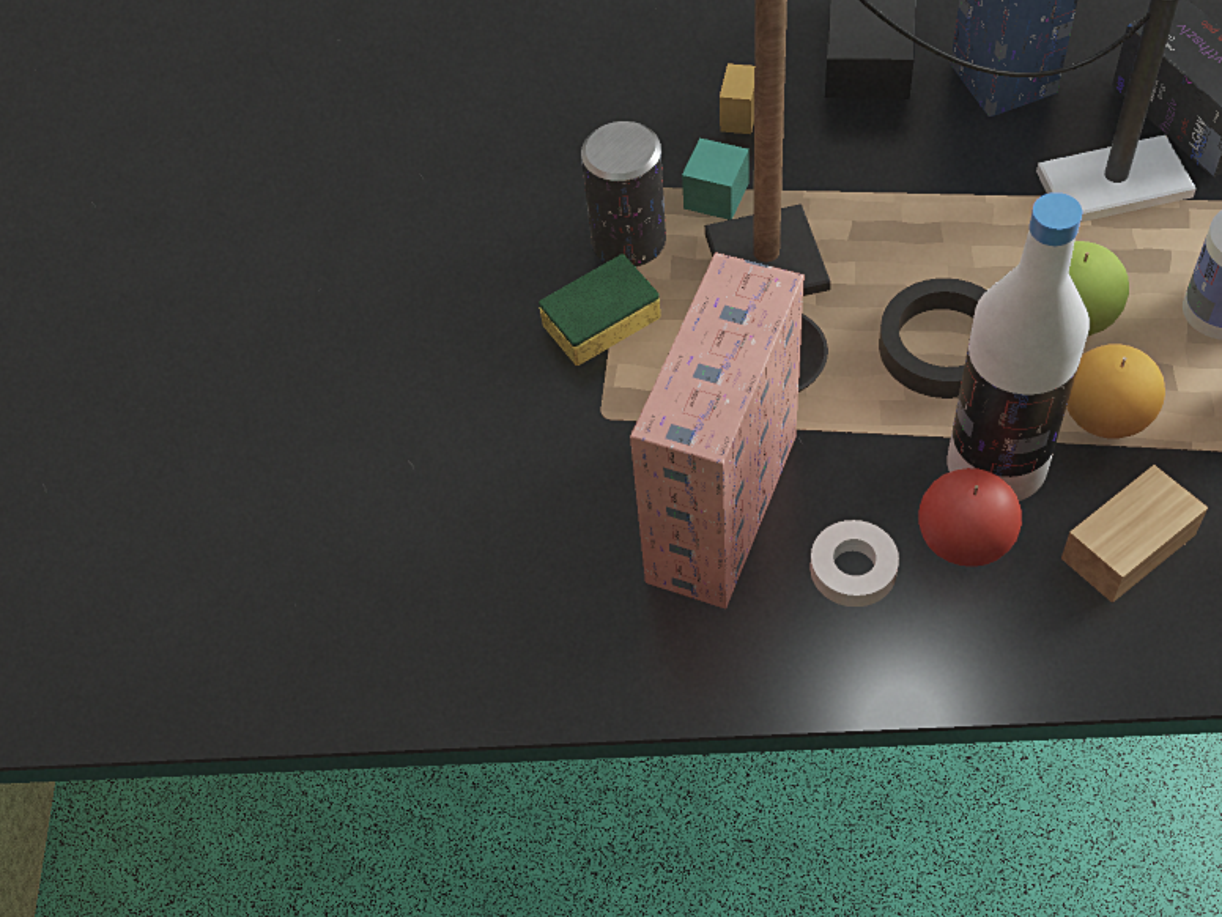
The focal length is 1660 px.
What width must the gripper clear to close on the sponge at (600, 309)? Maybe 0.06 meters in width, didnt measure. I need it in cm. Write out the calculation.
Depth ≈ 140.5 cm
Edges: (582, 277), (618, 340)
Apparent span = √((618 − 582)² + (340 − 277)²) = 73 px
Physical span = depth × apparent span ÷ focal length = 140.5 × 73 ÷ 1660 = 6.2 cm
